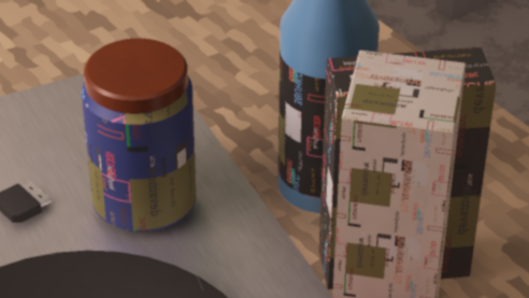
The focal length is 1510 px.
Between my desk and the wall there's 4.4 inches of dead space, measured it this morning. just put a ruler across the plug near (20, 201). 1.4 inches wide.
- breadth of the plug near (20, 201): 1.4 inches
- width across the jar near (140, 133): 3 inches
